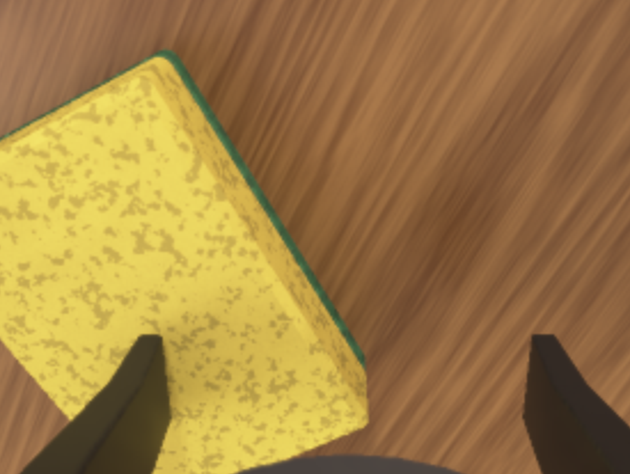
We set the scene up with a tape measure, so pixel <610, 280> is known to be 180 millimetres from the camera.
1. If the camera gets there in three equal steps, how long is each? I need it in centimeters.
6 cm
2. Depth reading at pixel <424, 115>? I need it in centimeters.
16.2 cm
